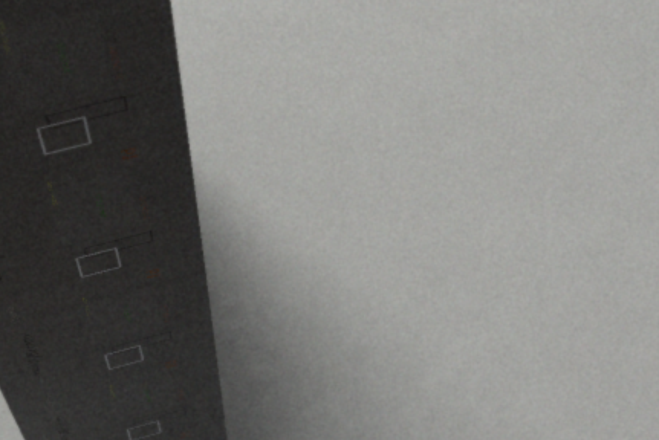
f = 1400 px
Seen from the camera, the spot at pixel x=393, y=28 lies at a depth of 58.4 cm.
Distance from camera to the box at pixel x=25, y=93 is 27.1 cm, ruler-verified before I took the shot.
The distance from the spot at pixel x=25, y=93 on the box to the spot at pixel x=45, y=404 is 14.7 cm.
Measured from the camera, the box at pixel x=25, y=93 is 27.1 cm away.
